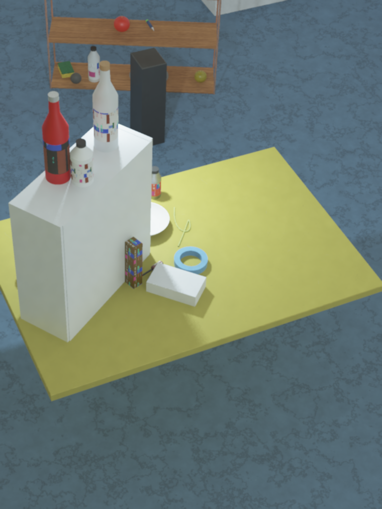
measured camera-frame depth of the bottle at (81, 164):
3.08 meters
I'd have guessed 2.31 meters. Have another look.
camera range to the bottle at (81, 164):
3.08 meters
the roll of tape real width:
0.12 meters
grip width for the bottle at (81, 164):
0.07 meters
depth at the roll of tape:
3.66 meters
